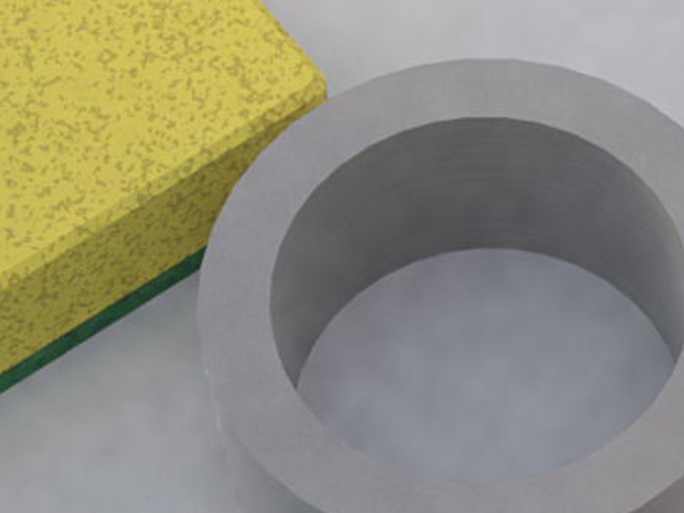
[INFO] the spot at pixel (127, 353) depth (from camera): 0.616 m
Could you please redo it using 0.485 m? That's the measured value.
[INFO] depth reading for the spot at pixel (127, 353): 0.485 m
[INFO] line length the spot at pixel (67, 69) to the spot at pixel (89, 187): 0.022 m
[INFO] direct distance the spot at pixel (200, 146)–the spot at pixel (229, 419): 0.052 m
